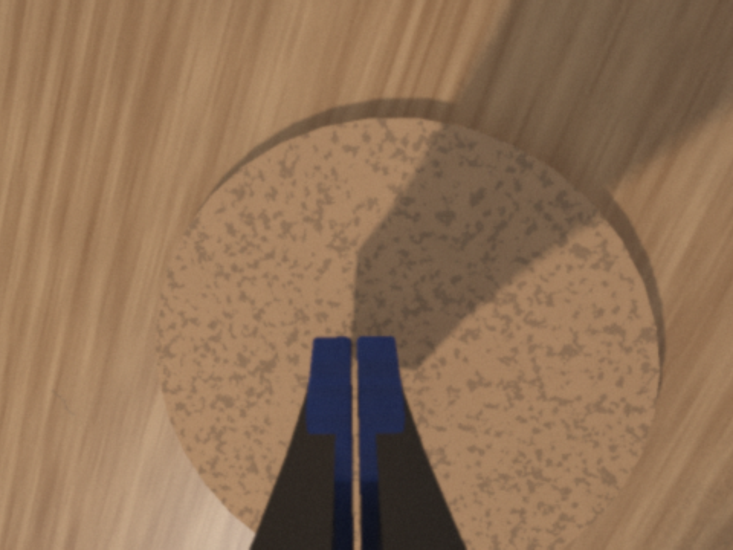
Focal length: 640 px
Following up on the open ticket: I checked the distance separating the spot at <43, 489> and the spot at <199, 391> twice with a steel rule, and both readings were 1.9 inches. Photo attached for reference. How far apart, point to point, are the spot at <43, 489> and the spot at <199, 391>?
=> 1.9 inches
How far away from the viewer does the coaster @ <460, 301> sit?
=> 4.3 inches
